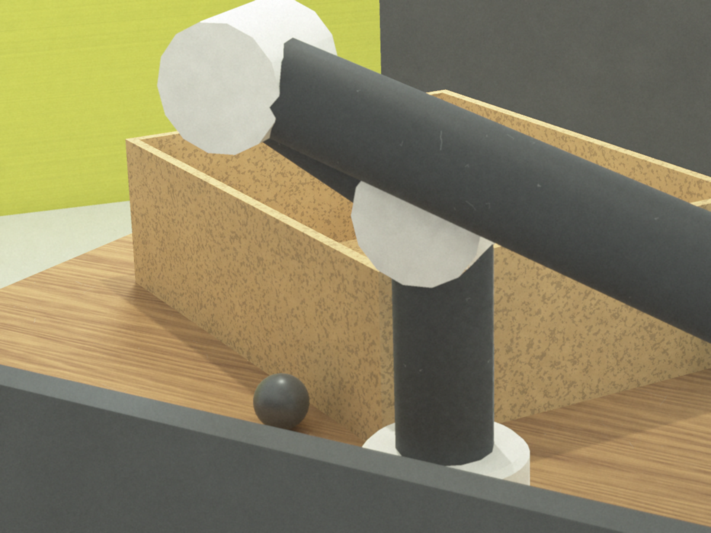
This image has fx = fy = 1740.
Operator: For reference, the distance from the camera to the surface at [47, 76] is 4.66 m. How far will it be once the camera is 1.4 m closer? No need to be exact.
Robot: 3.26 m
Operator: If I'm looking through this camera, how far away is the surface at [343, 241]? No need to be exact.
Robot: approximately 1.69 m
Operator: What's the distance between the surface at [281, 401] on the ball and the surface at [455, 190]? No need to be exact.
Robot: approximately 0.32 m
